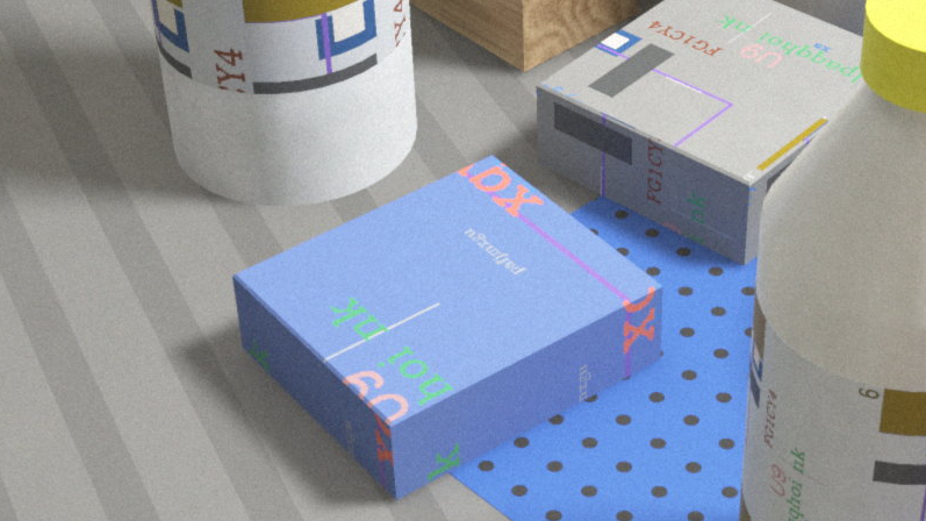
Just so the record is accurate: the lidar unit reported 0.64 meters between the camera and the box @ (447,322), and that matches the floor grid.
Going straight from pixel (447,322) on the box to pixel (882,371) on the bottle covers 0.188 meters.
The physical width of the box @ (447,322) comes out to 0.11 meters.
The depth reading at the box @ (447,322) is 0.64 meters.
